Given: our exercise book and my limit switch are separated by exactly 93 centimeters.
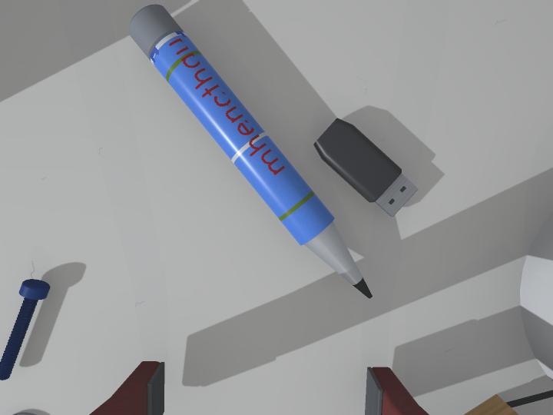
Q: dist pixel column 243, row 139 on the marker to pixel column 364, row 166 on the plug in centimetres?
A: I'd say 4.5 centimeters.
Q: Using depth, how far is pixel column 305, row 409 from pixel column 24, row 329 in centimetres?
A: Just about 11.3 centimeters.
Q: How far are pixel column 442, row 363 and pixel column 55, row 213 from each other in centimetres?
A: The distance is about 16.3 centimeters.
